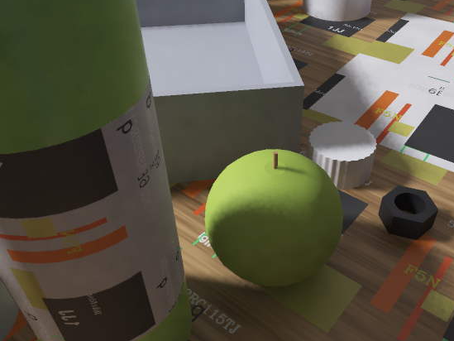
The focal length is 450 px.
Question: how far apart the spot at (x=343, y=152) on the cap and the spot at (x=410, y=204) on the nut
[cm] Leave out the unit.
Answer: 6

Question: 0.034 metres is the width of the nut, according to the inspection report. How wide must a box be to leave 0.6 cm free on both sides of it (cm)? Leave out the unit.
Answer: 4.6

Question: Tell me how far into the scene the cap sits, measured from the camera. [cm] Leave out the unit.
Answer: 31.5

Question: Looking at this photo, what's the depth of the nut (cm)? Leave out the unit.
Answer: 30.4

